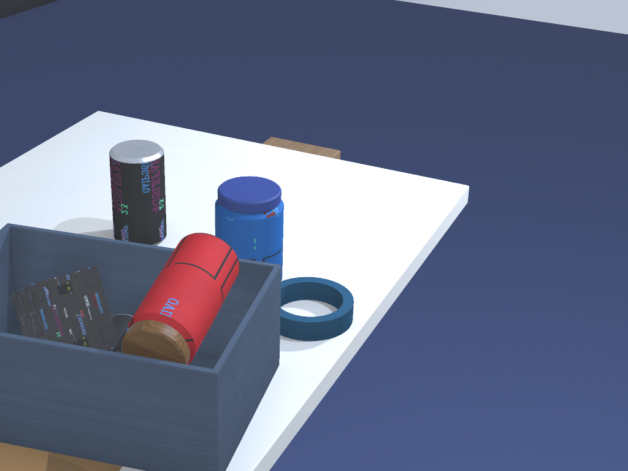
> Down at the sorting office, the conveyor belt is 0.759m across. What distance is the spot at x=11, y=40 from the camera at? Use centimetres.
The camera is 477.2 centimeters from the spot at x=11, y=40.
